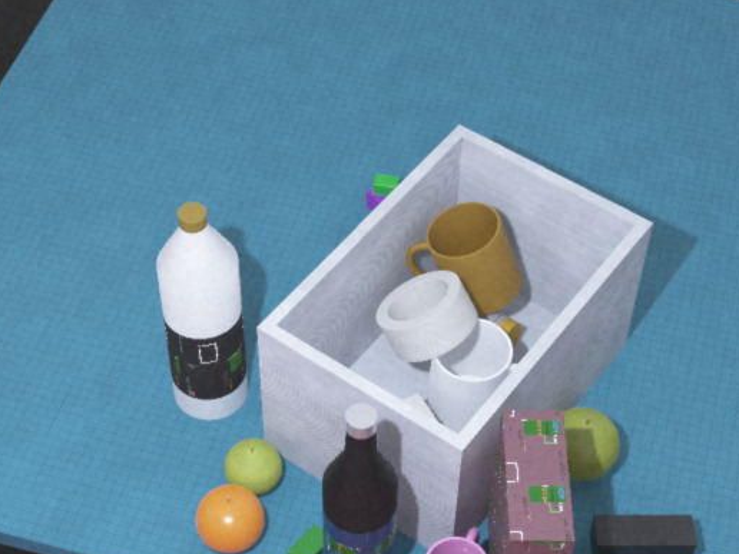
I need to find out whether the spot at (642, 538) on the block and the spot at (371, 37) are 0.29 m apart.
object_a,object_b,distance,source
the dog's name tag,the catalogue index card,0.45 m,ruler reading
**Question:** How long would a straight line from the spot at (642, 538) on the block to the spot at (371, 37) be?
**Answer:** about 0.9 m

